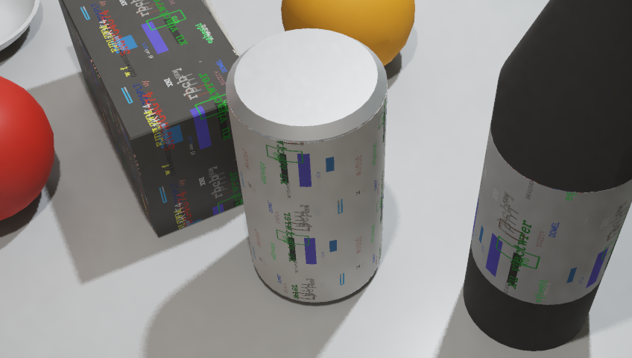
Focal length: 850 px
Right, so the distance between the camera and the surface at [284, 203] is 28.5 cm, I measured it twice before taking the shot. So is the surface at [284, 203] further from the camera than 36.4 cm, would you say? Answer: No.
